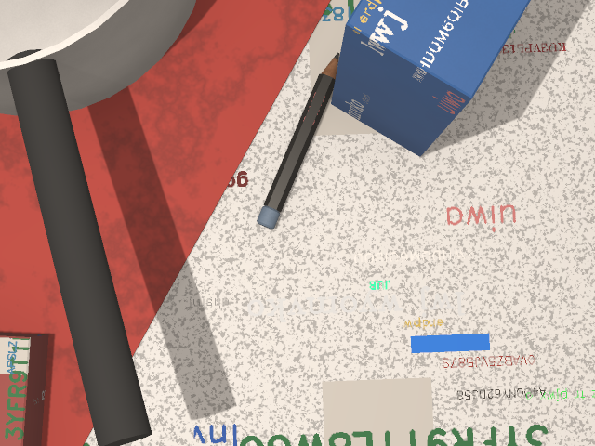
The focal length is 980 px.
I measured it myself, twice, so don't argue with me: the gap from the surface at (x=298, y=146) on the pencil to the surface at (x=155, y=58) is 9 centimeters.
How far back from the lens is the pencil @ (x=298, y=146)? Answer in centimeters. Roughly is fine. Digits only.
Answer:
52
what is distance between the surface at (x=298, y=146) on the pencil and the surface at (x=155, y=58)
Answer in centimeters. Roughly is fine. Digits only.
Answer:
9
